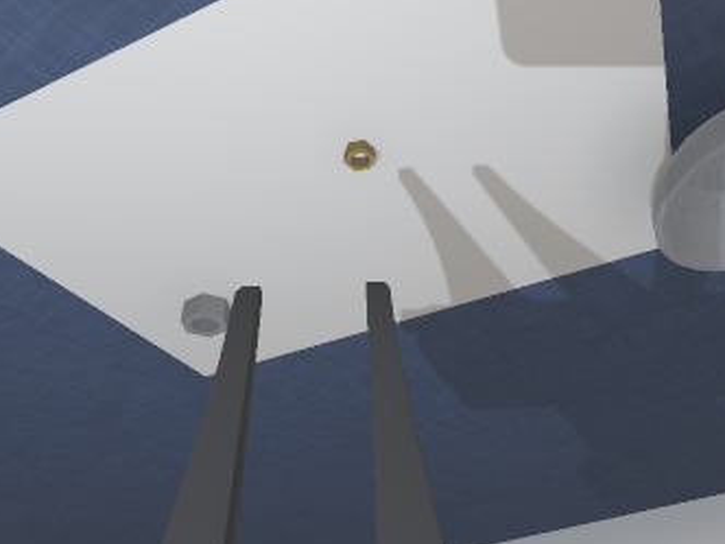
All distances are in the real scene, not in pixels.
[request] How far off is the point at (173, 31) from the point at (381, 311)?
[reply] 14.6 centimetres
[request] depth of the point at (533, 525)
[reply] 87.1 centimetres
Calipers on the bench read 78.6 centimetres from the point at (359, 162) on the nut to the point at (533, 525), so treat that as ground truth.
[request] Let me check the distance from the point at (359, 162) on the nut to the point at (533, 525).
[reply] 78.6 centimetres
